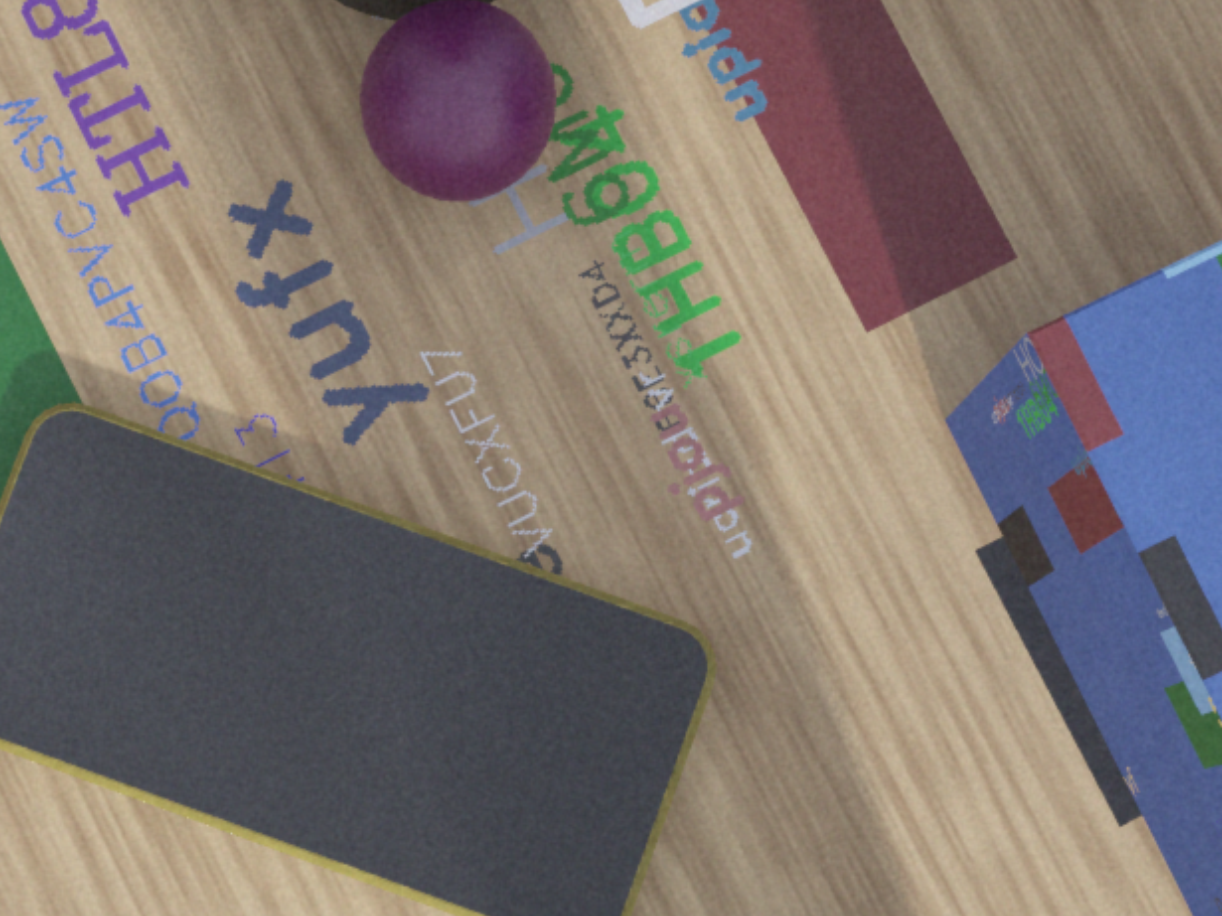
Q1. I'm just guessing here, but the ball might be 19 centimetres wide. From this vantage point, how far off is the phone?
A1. Close to 51.5 centimetres.

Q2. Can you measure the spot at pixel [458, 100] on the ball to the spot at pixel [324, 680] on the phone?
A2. Just about 11.8 centimetres.

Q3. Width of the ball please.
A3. Something like 3.9 centimetres.

